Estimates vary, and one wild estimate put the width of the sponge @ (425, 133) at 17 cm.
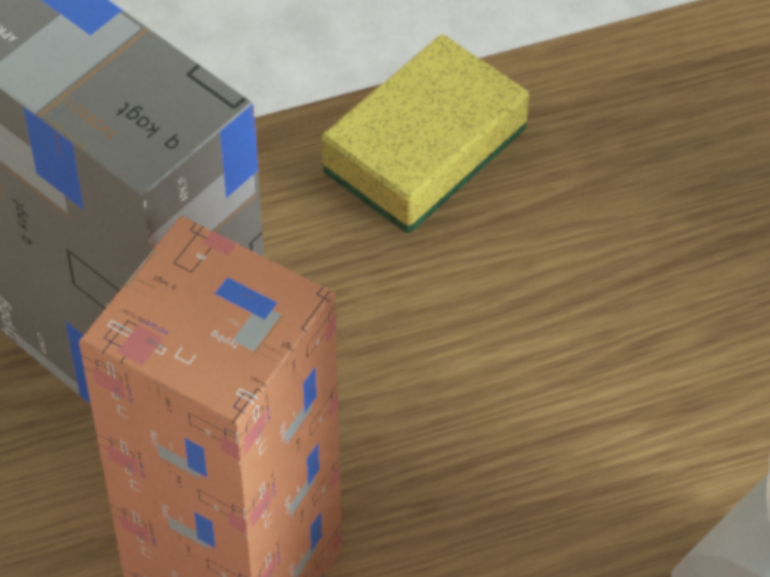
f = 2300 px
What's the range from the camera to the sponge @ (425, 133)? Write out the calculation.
Actual size ≈ 6.3 cm
Edge pixels: (382, 84), (468, 179)
Size in the image = √((468 − 382)² + (179 − 84)²) = 128 px
Depth = focal length × actual size ÷ size in the image = 2300 × 6.3 ÷ 128 = 113.2 cm
